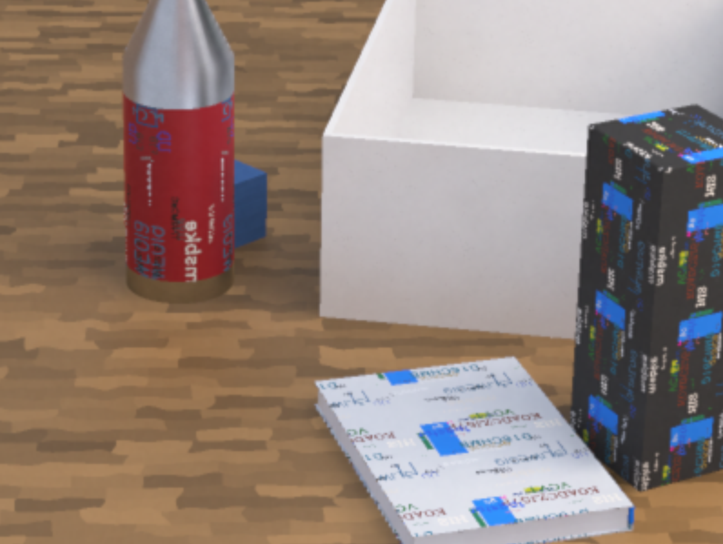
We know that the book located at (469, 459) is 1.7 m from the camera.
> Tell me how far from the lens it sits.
1.7 m
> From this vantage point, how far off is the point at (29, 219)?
2.1 m
